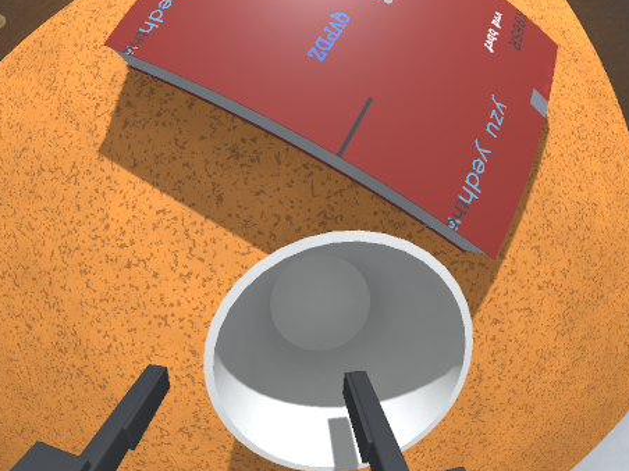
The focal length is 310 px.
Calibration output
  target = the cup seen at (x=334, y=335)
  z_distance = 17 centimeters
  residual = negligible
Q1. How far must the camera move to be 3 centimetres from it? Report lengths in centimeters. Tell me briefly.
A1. That comes to 14 centimetres.

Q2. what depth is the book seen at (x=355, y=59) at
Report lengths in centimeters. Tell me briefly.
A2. It's 13.5 centimetres away.

